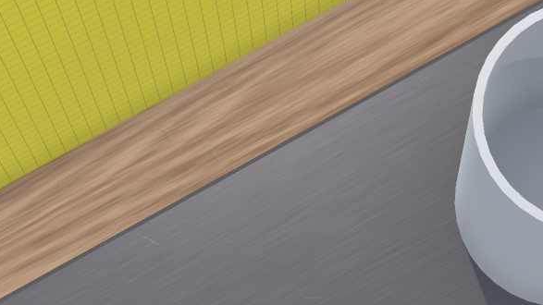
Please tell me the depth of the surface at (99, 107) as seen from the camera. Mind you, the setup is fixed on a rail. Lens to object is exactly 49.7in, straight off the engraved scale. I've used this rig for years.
Depth: 49.7in.
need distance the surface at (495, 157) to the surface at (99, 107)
26.1in
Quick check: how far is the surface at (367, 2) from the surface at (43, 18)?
I get 11.5in.
